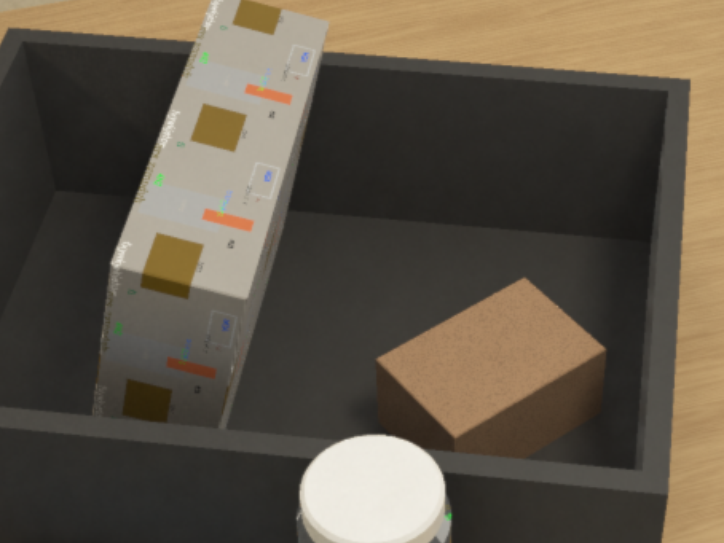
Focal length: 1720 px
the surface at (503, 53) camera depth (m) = 1.191
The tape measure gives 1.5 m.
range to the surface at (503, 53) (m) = 1.5
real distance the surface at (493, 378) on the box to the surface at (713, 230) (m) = 0.289
